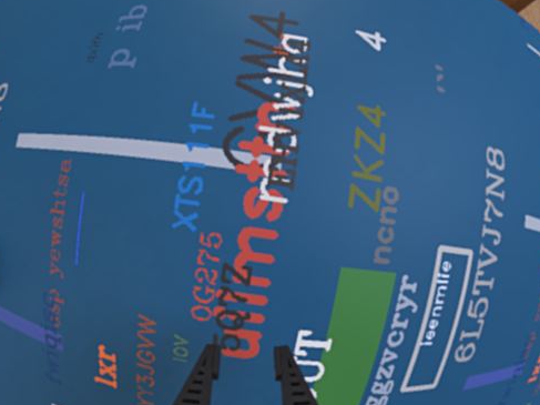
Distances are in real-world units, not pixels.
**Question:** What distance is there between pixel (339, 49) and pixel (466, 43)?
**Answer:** 124 millimeters.

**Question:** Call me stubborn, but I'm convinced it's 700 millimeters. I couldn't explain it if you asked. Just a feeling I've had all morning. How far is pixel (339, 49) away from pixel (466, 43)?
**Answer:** 124 millimeters.

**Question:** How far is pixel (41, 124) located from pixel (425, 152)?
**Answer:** 258 millimeters.

